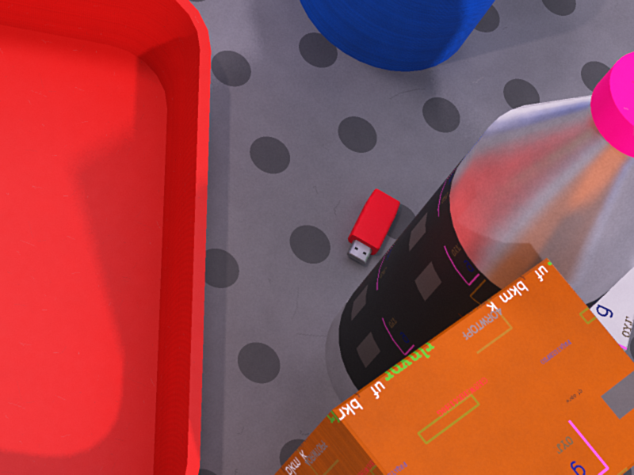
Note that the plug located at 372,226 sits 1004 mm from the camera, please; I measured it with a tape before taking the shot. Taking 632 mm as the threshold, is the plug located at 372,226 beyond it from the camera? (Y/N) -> Y.
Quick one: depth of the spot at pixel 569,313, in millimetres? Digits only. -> 793
